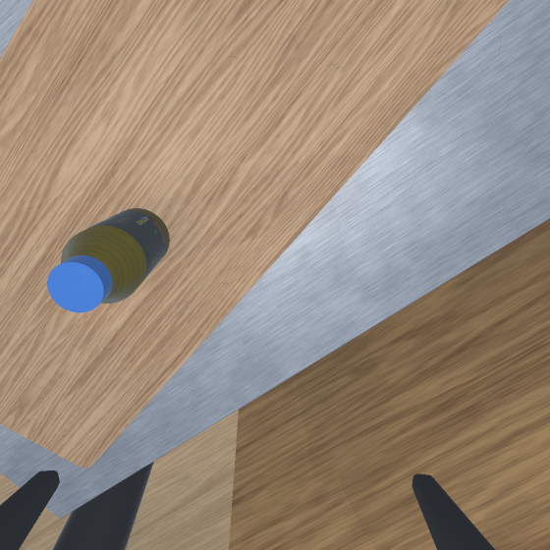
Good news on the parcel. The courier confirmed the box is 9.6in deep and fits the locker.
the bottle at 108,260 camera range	8.5in.
